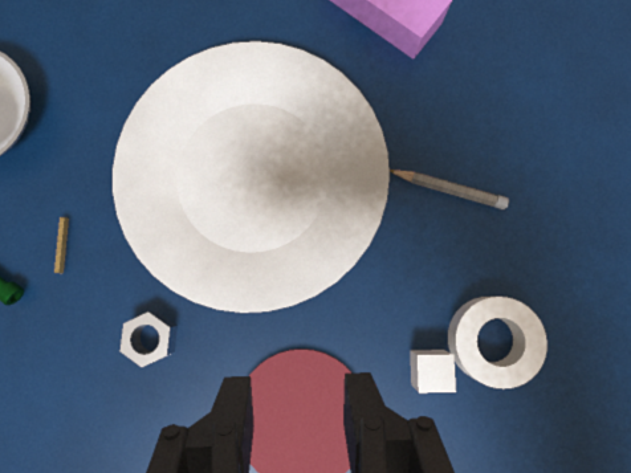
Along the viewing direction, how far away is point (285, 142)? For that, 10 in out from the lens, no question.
The depth is 10 in.
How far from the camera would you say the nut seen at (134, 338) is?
The depth is 9.3 in.
